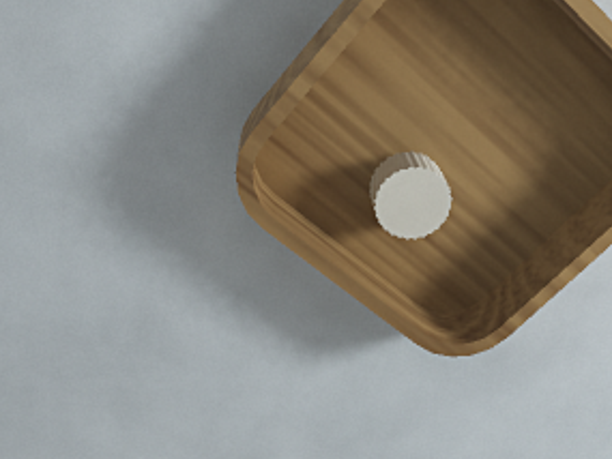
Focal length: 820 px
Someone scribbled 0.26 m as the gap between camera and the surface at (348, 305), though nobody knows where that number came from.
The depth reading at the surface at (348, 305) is 0.3 m.
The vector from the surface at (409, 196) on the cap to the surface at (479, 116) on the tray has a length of 0.04 m.
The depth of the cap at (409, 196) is 0.27 m.
